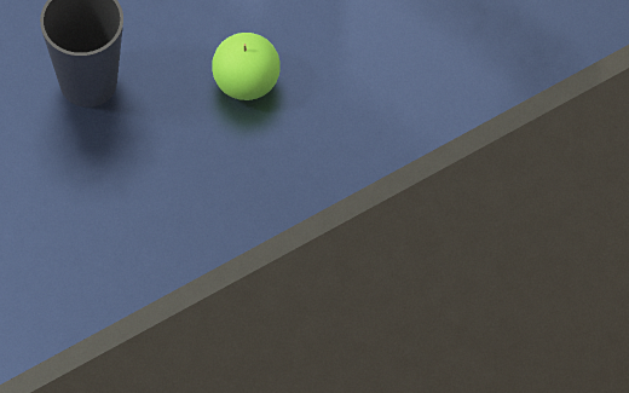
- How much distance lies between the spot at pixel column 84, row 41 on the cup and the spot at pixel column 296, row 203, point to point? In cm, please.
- Roughly 25 centimeters.
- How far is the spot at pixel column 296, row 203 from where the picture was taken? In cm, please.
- Roughly 519 centimeters.
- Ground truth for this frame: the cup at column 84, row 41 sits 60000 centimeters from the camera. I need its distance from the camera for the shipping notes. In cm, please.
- About 525 centimeters, going by the photo. Is 60000 centimeters a typo?
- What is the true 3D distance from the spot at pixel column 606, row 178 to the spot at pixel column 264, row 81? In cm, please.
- Roughly 32 centimeters.
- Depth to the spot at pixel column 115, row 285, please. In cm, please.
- Roughly 516 centimeters.
